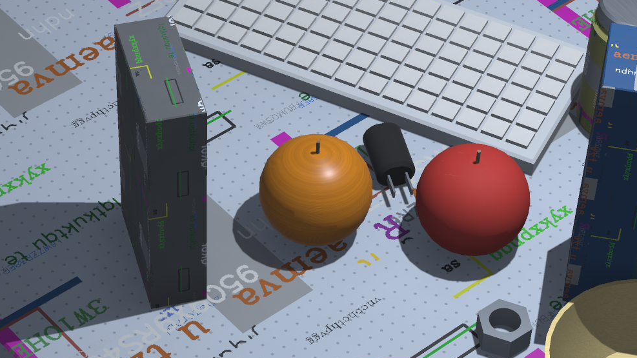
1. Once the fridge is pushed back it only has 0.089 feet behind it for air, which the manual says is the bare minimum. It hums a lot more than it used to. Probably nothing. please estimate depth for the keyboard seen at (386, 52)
It's 5.1 feet away.
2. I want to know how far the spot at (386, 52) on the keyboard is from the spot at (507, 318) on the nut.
I'd say 0.8 feet.
